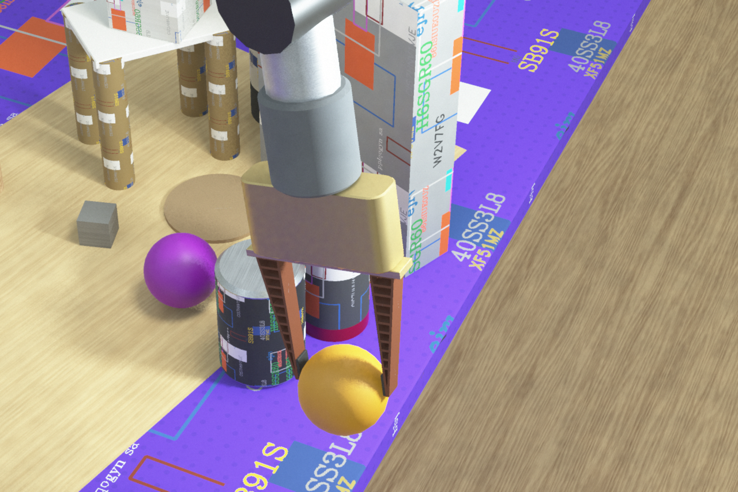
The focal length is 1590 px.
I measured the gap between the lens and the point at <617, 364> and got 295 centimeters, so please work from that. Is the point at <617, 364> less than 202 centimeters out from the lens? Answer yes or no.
no

